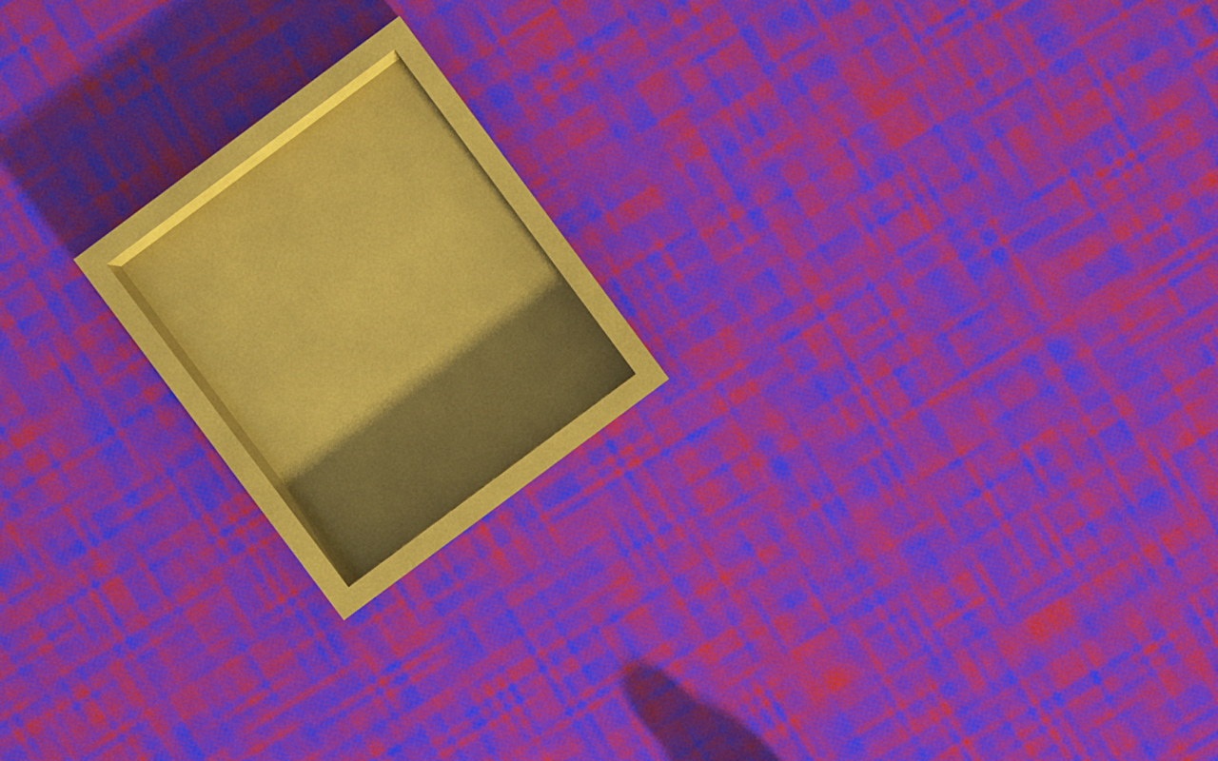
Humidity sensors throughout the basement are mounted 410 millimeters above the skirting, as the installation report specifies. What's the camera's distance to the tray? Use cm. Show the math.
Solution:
Actual span ≈ 10.1 cm
Opposite edges: (208, 440), (533, 197)
Apparent span = √((533 − 208)² + (440 − 197)²) = 406 px
Focal length ≈ 1880 px
Distance from the camera = focal length × actual span ÷ apparent span = 1880 × 10.1 ÷ 406 = 46.8 cm
